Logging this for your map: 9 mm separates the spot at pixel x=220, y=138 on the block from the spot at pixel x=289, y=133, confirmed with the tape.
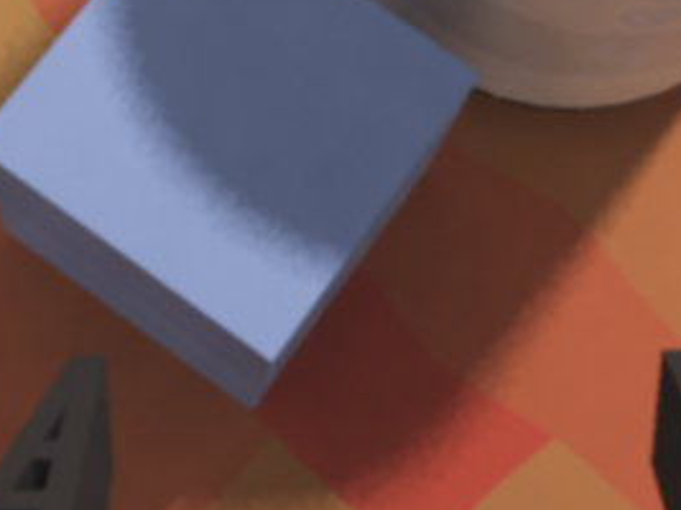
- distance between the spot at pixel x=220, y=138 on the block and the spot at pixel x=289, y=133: 9 mm.
